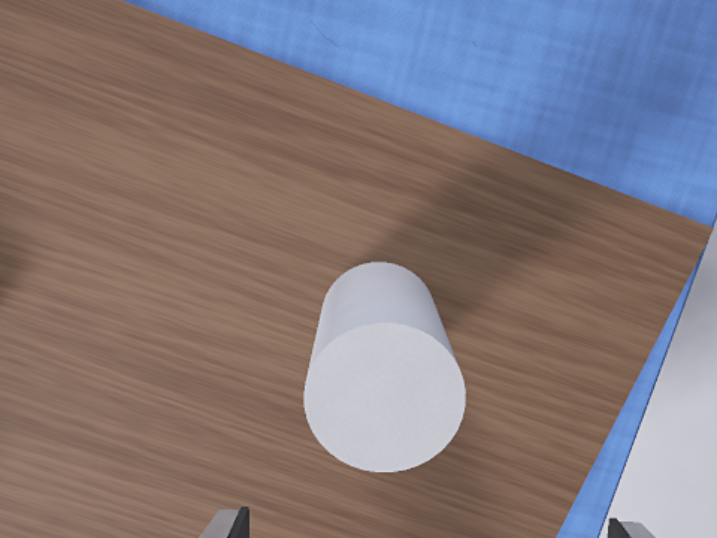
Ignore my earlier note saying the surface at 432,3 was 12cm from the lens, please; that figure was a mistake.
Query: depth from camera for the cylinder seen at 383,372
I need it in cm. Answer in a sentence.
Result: The depth of the cylinder seen at 383,372 is 15.5cm.
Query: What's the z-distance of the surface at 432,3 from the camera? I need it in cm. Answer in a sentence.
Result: The surface at 432,3 sits 19.8cm from the camera.
